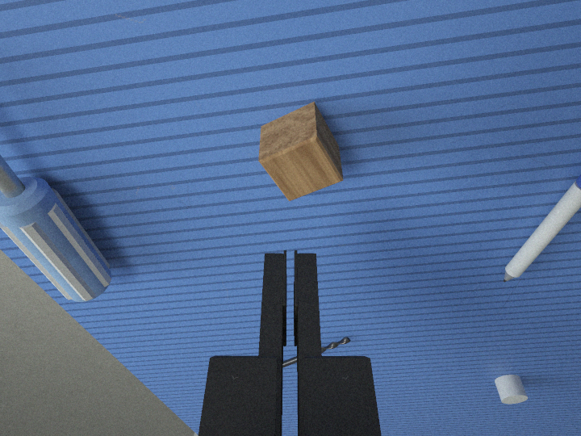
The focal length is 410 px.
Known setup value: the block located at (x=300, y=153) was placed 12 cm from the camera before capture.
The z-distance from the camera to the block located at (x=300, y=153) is 12 cm.
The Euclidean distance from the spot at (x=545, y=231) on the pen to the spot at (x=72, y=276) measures 19.1 cm.
